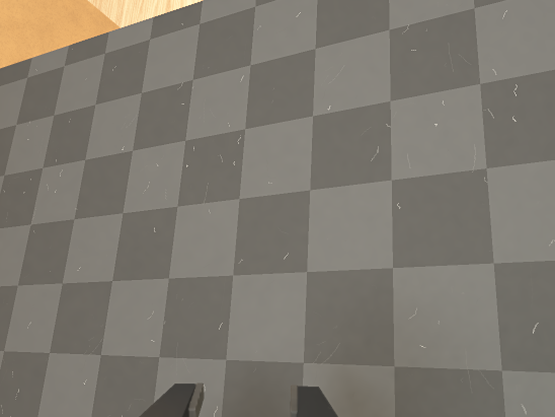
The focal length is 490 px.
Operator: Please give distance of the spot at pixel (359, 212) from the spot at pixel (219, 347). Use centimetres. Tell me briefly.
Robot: Close to 12.3 cm.
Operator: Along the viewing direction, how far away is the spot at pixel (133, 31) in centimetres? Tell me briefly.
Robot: 45.5 cm or so.
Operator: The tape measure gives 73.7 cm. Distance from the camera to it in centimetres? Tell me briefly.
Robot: 73.7 cm from the camera.
